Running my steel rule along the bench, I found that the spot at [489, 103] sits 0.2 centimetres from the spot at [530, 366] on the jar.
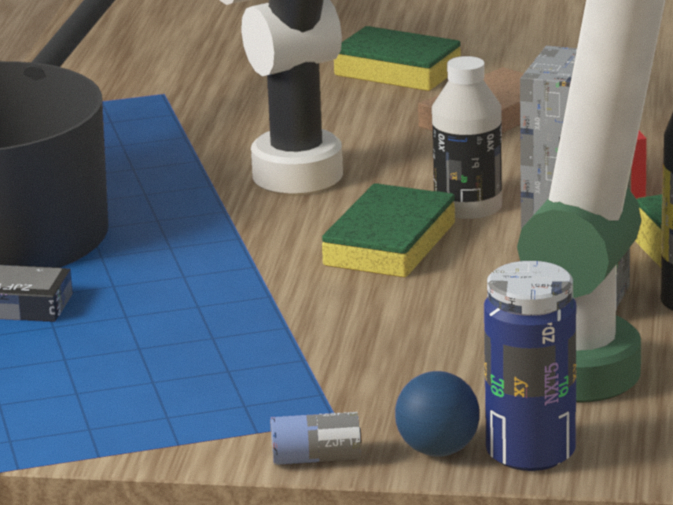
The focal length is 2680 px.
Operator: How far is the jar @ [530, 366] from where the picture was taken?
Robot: ~182 centimetres
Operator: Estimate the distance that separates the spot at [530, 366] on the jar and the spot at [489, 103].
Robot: Roughly 45 centimetres. The 0.2 centimetres figure must have the wrong number or unit.
